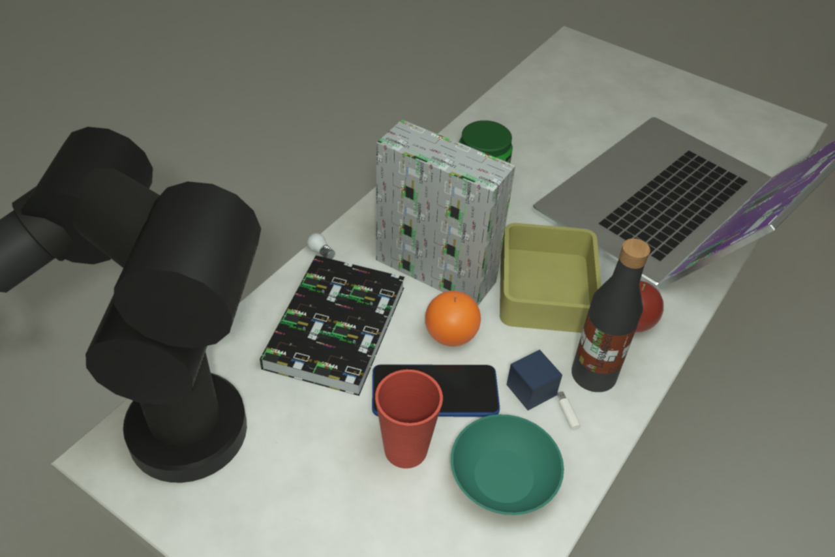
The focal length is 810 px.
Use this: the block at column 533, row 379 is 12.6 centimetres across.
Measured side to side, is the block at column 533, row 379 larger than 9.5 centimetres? yes
